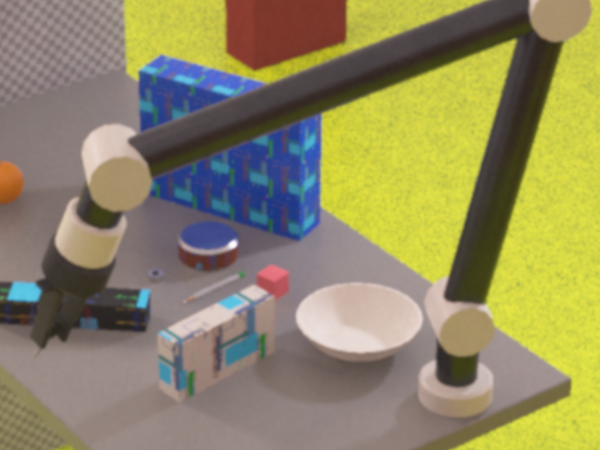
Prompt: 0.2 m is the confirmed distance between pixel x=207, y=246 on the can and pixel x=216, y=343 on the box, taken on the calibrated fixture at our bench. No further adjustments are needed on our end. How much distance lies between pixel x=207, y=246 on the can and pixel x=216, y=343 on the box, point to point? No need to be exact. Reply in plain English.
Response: Measured point to point, pixel x=207, y=246 on the can and pixel x=216, y=343 on the box are 0.2 m apart.

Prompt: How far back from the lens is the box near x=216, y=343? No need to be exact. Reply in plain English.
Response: The distance between the lens and the box near x=216, y=343 is 2 m.

